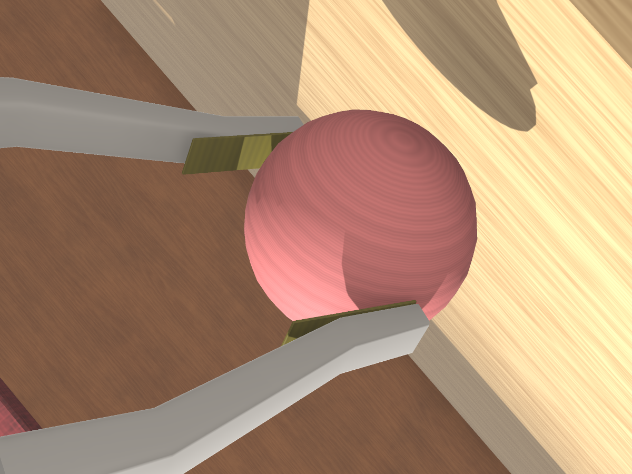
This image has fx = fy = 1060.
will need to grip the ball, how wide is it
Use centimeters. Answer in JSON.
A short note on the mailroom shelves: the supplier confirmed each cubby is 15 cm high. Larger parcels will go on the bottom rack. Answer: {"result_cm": 6.4}
